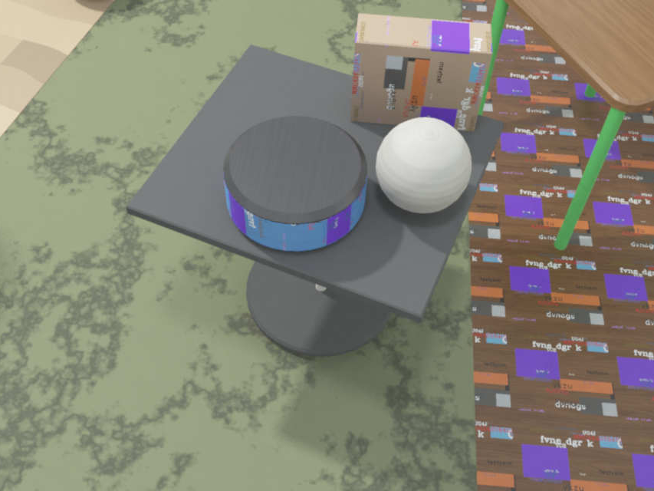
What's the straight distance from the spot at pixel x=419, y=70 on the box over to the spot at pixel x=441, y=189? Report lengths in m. 0.088 meters or so.
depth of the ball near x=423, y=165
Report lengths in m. Depth: 0.445 meters.
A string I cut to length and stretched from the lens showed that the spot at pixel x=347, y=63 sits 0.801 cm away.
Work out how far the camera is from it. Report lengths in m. It looks closer to 0.801 meters, so I'd double-check that 0.801 cm.
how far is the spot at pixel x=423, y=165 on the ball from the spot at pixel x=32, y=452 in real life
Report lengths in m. About 0.337 meters, straight-line.
